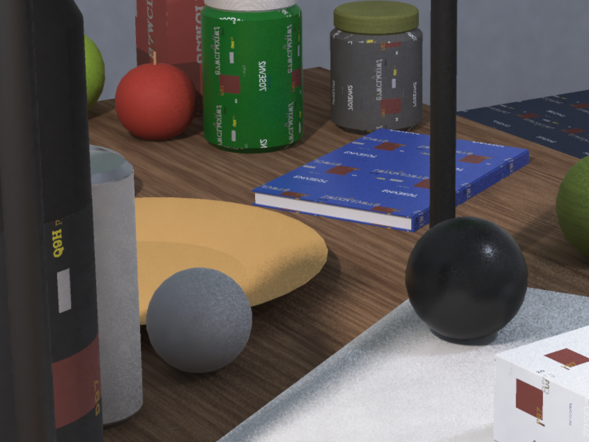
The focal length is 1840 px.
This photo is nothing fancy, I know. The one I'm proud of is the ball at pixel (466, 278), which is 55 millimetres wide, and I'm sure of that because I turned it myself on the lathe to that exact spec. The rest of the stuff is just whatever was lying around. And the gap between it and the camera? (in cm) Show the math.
Physical span = 5.5 cm (as stated)
Edges: (406, 277), (527, 277)
Span in pixels = 527 - 406 = 121 px
Distance = focal length × physical span / span in pixels = 1840 × 5.5 / 121 = 83.6 cm
